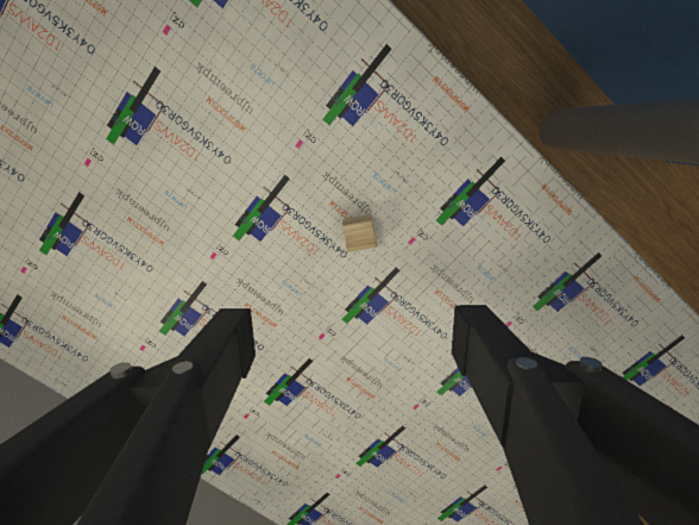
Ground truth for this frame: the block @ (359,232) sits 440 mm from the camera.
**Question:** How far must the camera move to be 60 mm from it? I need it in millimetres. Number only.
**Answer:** 380

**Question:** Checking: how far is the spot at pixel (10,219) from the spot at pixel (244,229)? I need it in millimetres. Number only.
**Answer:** 288

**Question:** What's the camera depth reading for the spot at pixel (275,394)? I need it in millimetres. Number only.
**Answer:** 553

